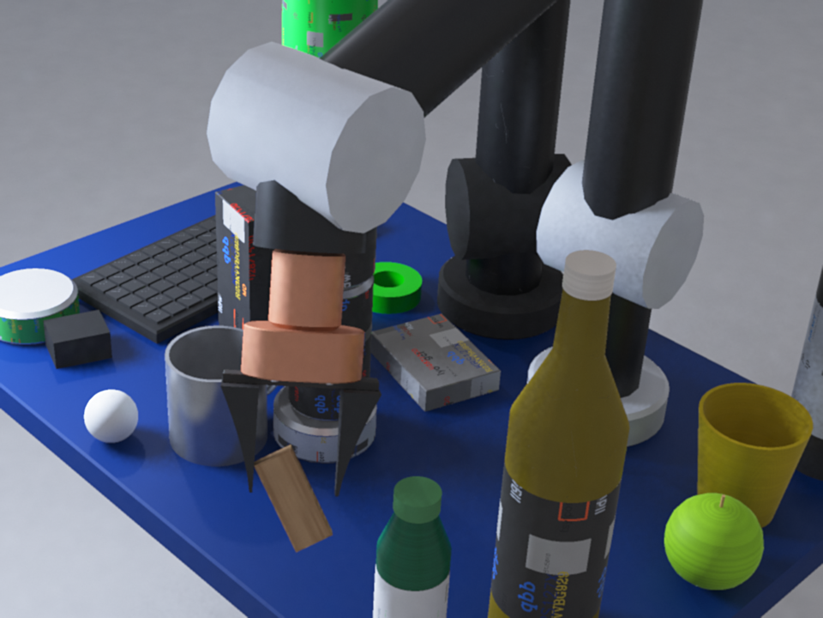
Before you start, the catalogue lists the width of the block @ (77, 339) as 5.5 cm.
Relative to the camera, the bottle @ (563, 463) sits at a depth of 83.7 cm.
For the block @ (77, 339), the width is 5.5 cm.
